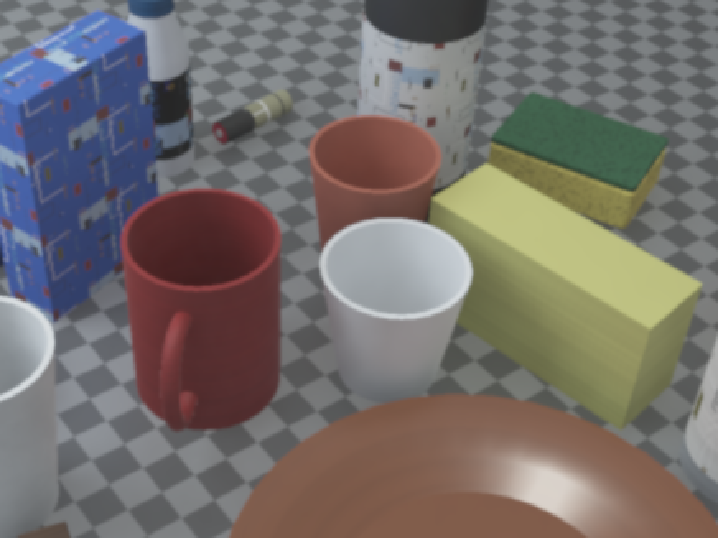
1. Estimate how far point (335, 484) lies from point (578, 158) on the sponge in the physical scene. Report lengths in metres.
The 3D distance between point (578, 158) on the sponge and point (335, 484) comes to 0.314 metres.
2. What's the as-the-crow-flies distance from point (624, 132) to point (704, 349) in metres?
The vector from point (624, 132) to point (704, 349) has a length of 0.182 metres.
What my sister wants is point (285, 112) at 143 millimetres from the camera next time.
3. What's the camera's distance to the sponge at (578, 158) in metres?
The z-distance from the camera to the sponge at (578, 158) is 0.836 metres.
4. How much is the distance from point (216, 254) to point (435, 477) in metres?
The Euclidean distance from point (216, 254) to point (435, 477) measures 0.181 metres.
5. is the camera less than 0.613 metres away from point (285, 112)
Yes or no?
No.
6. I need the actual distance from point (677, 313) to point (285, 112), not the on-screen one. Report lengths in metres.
Point (677, 313) and point (285, 112) are 0.367 metres apart.
